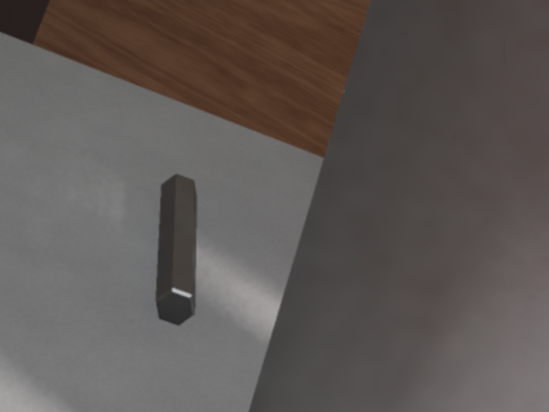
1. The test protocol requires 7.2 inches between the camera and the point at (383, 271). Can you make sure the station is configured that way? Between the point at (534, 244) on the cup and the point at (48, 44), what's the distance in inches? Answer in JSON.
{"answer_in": 113.4}
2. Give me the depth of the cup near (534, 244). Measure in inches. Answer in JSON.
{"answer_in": 15}
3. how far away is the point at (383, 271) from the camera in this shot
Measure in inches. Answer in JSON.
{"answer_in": 15.5}
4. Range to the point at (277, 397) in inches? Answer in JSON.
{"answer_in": 16.5}
